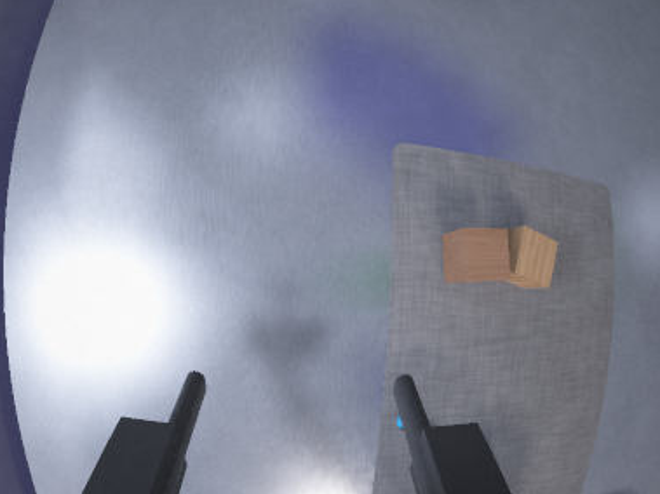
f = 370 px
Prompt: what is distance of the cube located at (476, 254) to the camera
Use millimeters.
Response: About 234 mm from the camera.

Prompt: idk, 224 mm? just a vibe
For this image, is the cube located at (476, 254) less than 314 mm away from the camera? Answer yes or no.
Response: yes

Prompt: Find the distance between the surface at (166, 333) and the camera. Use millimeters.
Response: Maybe 237 mm.

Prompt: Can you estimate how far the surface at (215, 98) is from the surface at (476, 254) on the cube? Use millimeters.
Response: Around 225 mm.

